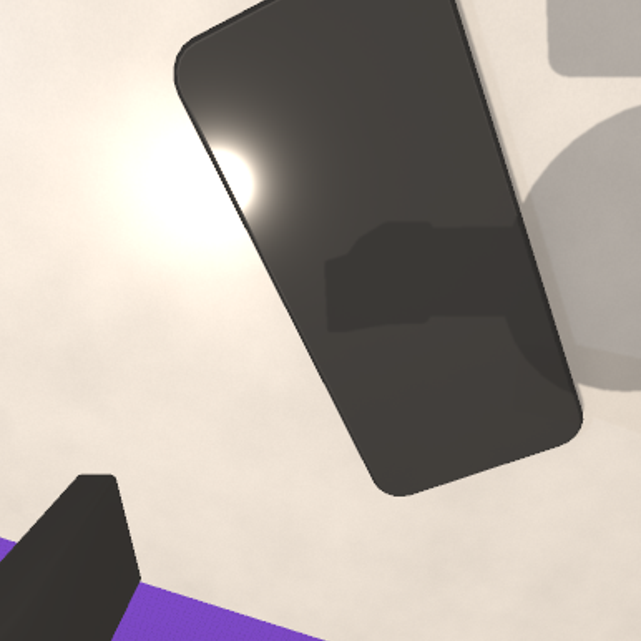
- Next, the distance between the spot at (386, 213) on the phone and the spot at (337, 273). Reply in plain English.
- A straight line from the spot at (386, 213) on the phone to the spot at (337, 273) would be 2.2 centimetres long.
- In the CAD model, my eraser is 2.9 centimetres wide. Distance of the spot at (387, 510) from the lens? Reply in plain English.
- The depth at the spot at (387, 510) is 20.4 centimetres.
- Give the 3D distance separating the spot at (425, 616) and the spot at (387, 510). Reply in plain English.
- The segment joining the spot at (425, 616) and the spot at (387, 510) has a length of 5.7 centimetres.
